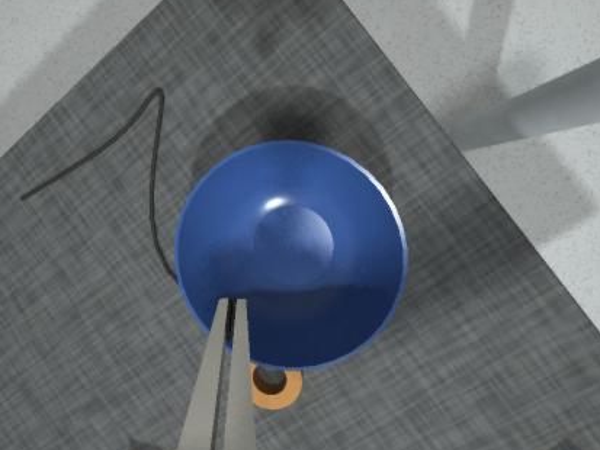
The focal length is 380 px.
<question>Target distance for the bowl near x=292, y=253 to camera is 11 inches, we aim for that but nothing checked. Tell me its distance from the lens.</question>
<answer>~13.9 inches</answer>
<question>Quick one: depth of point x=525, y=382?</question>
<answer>~13.9 inches</answer>
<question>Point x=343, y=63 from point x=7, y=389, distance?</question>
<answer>~19.7 inches</answer>
